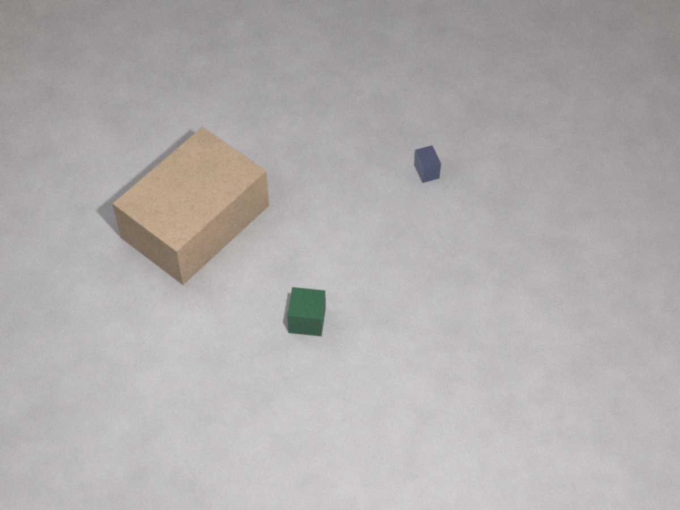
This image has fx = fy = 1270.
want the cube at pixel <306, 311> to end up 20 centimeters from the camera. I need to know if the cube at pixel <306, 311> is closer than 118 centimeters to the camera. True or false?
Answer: false
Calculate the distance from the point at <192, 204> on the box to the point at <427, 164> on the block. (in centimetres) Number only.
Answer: 39
